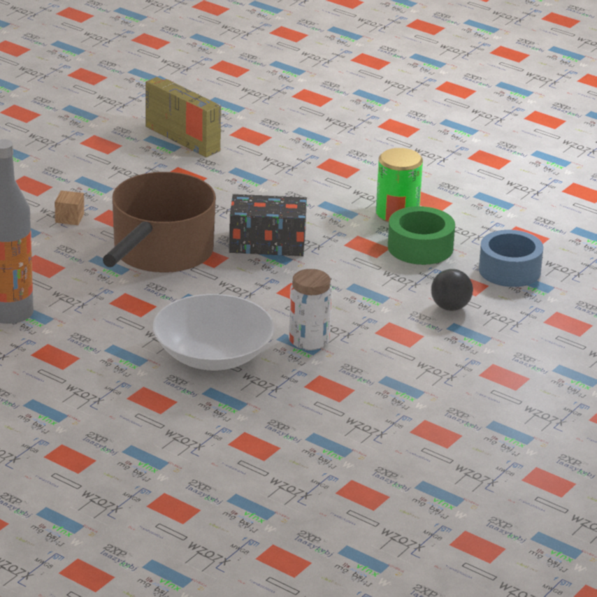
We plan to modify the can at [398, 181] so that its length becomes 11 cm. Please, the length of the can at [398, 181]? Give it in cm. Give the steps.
Distance ≈ 403.6 cm
Opposite edges: (398, 209), (401, 147)
Apparent size = √((401 − 398)² + (209 − 147)²) = 62 px
Focal length ≈ 2410 px
Physical size = distance × apparent size ÷ focal length = 403.6 × 62 ÷ 2410 = 10.4 cm
